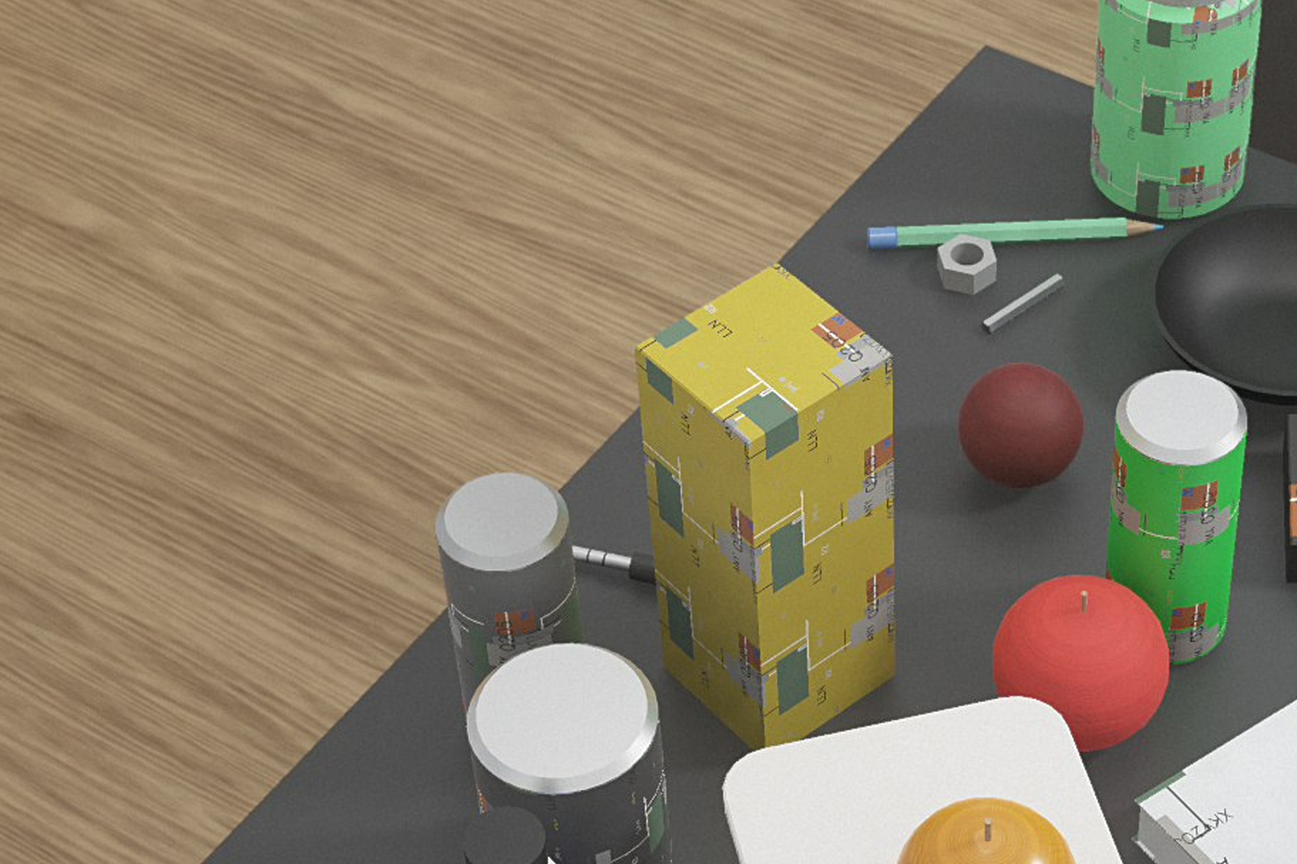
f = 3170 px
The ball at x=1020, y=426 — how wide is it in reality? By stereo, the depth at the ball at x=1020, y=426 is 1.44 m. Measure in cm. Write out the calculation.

Distance from the camera = 144.0 cm (given)
Edge pixels: (958, 425), (1082, 425)
Size in pixels = 1082 − 958 = 124 px
Physical size = distance from the camera × size in pixels / focal length = 144.0 × 124 / 3170 = 5.6 cm
